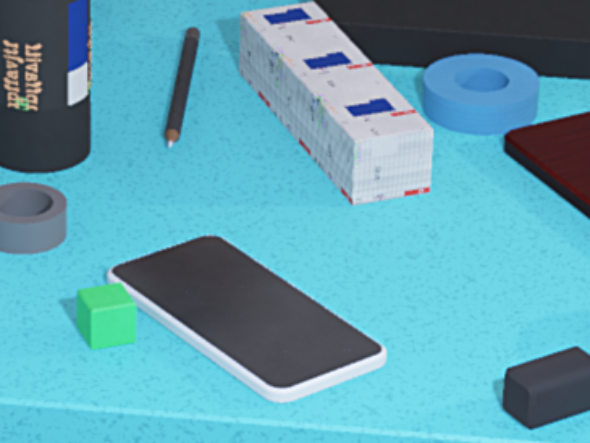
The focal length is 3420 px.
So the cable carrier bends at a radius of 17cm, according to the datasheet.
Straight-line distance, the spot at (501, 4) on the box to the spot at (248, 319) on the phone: 38cm.
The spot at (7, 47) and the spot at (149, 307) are 19cm apart.
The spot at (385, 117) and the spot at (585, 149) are 12cm apart.
